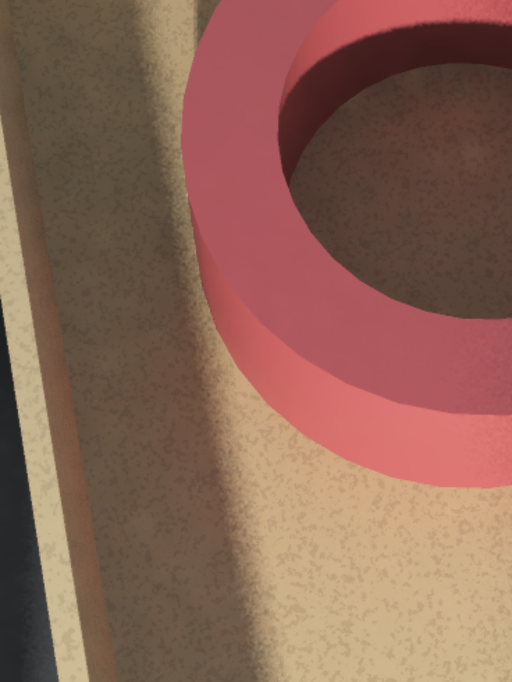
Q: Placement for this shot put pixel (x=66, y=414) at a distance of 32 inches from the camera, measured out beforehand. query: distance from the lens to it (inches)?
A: 32 inches.
